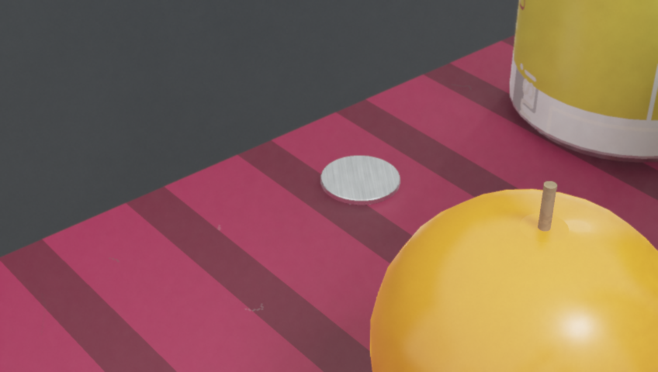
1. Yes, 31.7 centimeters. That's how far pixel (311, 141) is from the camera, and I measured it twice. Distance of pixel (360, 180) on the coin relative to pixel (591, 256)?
About 11.8 centimeters
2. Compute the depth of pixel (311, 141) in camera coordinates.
31.7 centimeters
